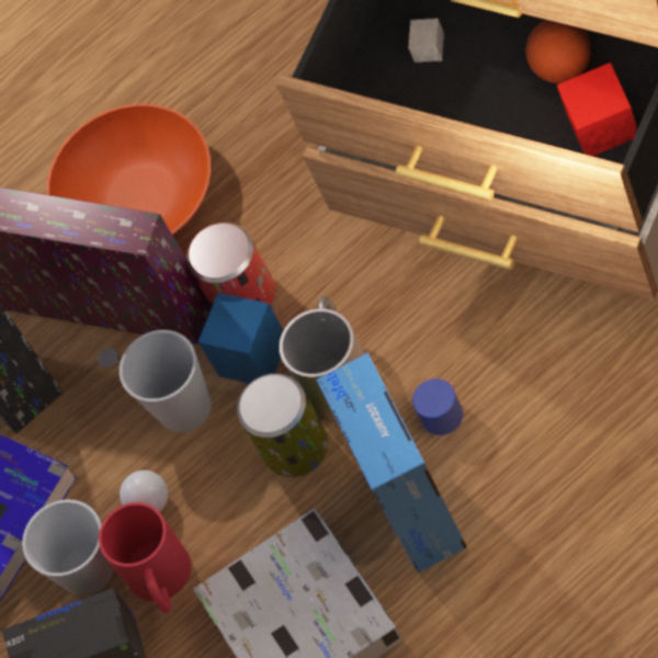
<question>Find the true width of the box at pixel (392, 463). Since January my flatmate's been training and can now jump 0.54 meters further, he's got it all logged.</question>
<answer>The box at pixel (392, 463): about 0.06 meters.</answer>
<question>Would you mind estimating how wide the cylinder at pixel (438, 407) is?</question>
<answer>I'd put it at 0.04 meters.</answer>
